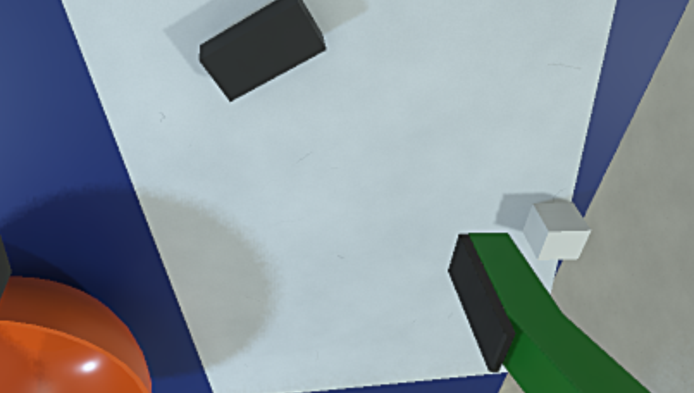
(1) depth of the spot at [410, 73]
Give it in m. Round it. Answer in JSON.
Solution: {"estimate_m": 0.25}
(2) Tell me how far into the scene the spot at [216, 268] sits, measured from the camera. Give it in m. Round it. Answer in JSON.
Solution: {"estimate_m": 0.31}
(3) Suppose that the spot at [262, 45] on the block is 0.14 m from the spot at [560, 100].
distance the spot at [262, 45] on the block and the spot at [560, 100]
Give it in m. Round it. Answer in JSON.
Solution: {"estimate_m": 0.14}
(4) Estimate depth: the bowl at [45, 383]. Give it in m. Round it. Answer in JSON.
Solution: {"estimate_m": 0.36}
